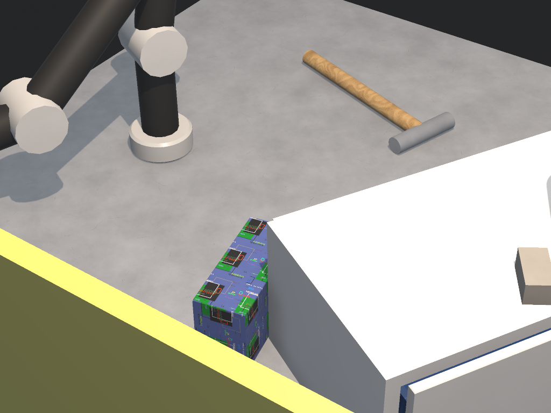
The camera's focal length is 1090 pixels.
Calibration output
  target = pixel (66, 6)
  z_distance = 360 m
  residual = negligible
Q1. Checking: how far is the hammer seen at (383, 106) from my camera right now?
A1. 167 centimeters

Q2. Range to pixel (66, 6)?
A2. 360 m can't be right. It looks like about 358 centimeters.

